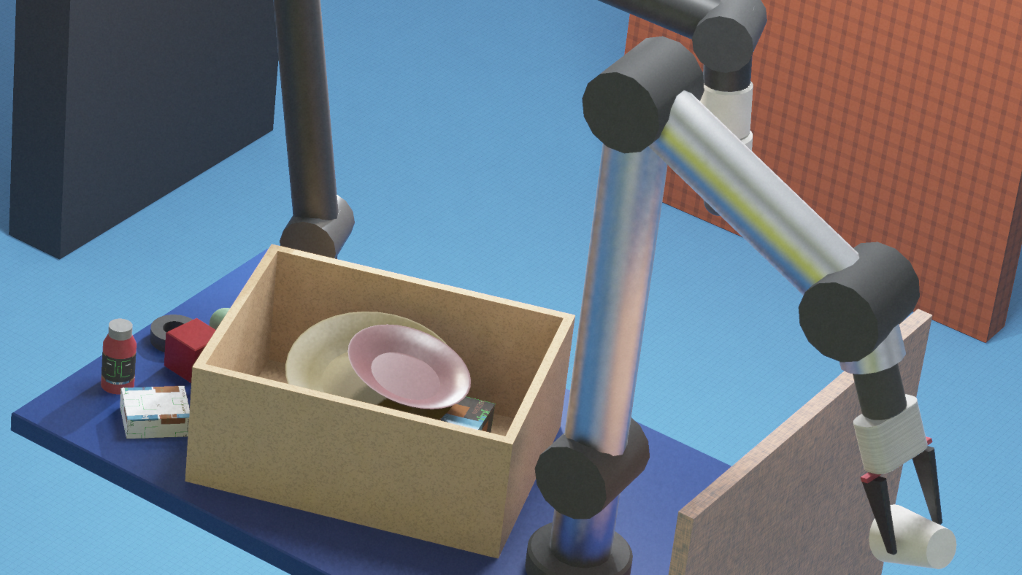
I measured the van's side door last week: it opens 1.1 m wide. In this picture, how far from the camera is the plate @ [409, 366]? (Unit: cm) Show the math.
Physical span ≈ 15.7 cm
Endpoints: (349, 342), (468, 390)
Span in the image = √((468 - 349)² + (390 - 342)²) = 128 px
Focal length ≈ 3610 px
Distance from the camera = focal length × physical span / span in the image = 3610 × 15.7 / 128 = 442.8 cm
